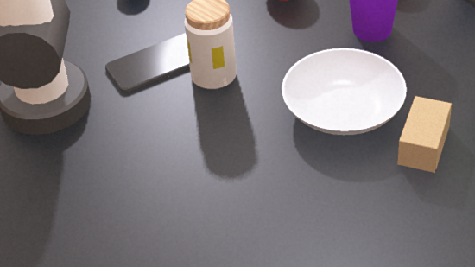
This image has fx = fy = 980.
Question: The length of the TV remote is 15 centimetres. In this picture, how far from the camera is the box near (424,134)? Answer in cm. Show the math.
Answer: Real size ≈ 9.3 cm
Edge pixels: (413, 168), (434, 100)
Size in the image = √((434 - 413)² + (168 - 100)²) = 71 px
Distance from the camera = focal length × real size / size in the image = 980 × 9.3 / 71 = 128.4 cm
